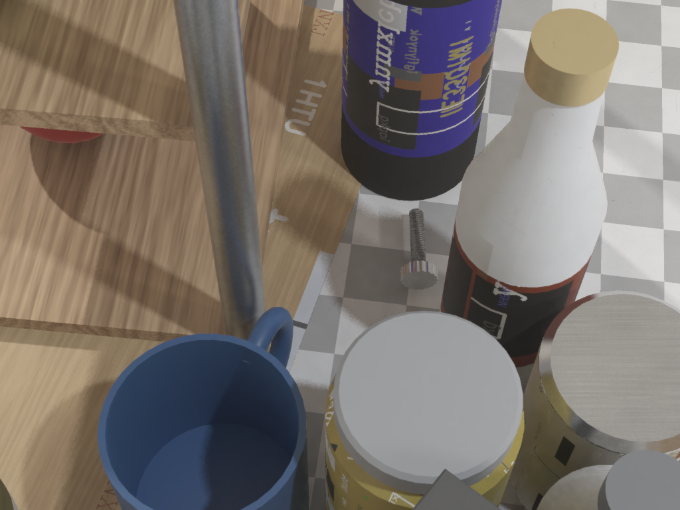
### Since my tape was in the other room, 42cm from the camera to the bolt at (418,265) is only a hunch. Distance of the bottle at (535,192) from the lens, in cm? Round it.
44

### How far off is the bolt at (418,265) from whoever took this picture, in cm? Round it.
60

